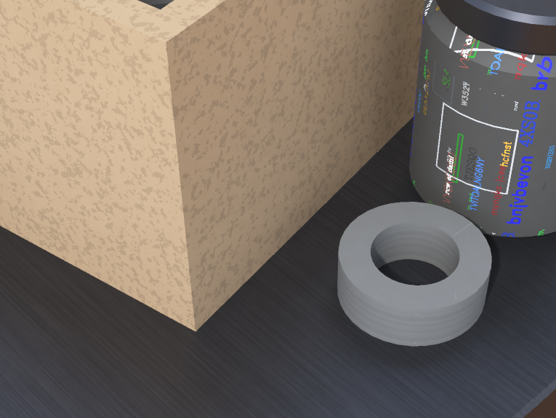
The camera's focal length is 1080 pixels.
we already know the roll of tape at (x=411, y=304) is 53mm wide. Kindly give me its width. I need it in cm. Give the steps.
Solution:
Actual size = 5.3 cm (as stated)
So the width is 5.3 cm.
